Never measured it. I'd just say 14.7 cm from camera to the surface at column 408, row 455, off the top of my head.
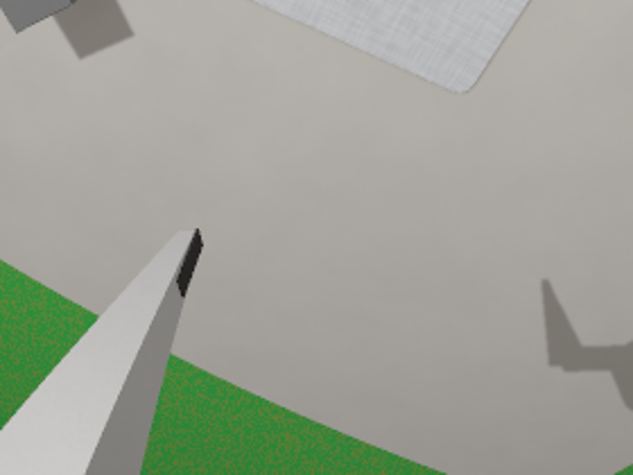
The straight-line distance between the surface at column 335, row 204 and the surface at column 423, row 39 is 15.1 cm.
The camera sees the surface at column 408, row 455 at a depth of 77.9 cm.
